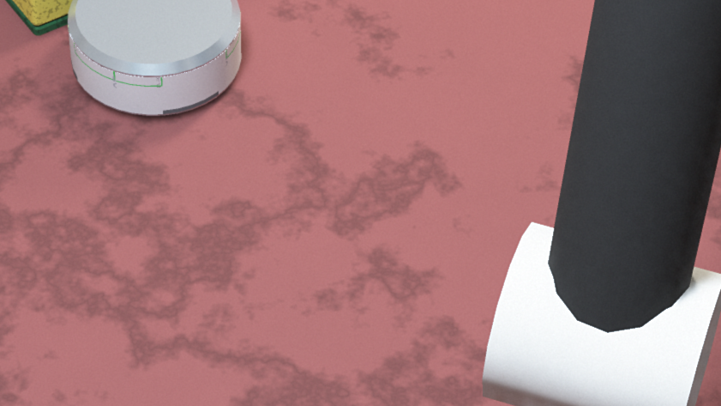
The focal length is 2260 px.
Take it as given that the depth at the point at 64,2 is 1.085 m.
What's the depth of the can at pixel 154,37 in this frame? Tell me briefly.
1.044 m from the camera.
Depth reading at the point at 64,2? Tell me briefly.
The depth is 1.085 m.
